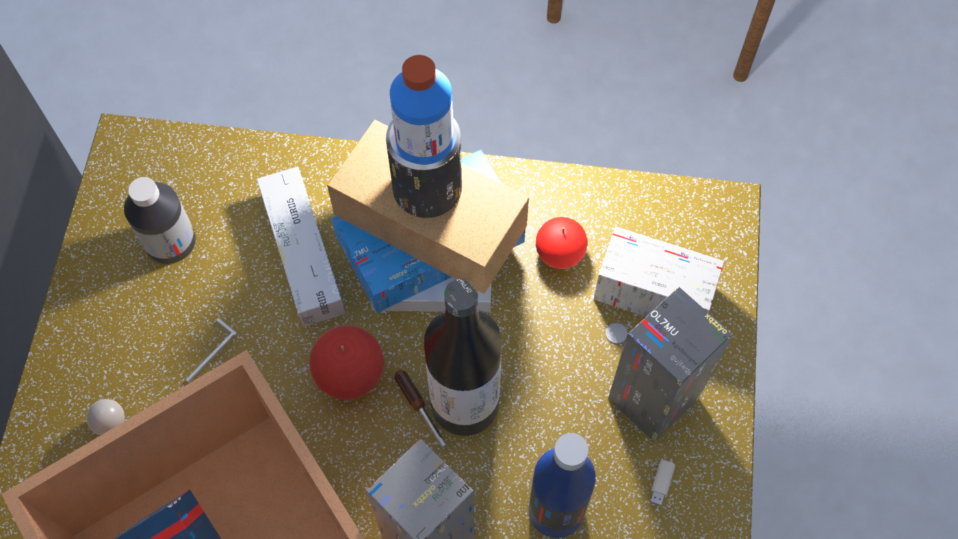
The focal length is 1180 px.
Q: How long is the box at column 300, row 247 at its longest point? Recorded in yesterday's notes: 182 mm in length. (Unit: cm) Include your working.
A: Actual size ≈ 18.2 cm (given)
No estimate is needed, so the answer is 18.2 cm.
